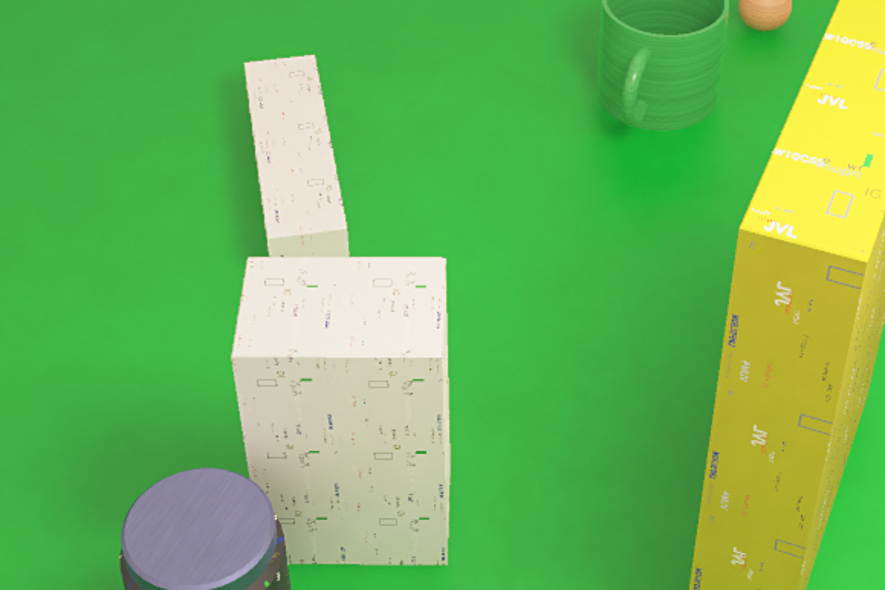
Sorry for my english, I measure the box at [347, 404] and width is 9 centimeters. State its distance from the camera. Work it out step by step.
Actual size = 9.0 cm (from the question)
Endpoints: (240, 411), (448, 411)
Size in the image = 448 - 240 = 208 px
Focal length ~ 1650 px
Depth = focal length * actual size / size in the image = 1650 * 9.0 / 208 = 71.4 cm
